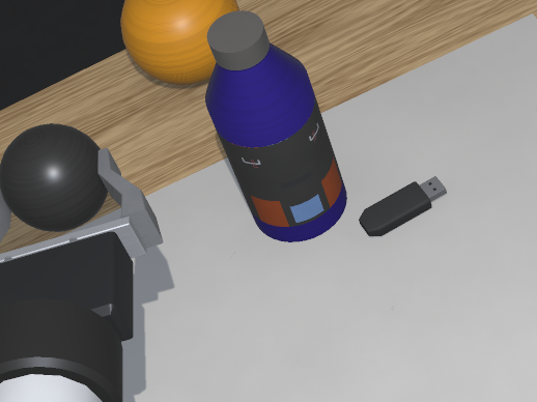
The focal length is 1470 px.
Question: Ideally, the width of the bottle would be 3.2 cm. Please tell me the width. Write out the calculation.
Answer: Distance from the camera ≈ 79.6 cm
Opposite edges: (221, 141), (319, 109)
Size in pixels = √((319 − 221)² + (141 − 109)²) = 103 px
Physical size = distance from the camera × size in pixels ÷ focal length = 79.6 × 103 ÷ 1470 = 5.6 cm
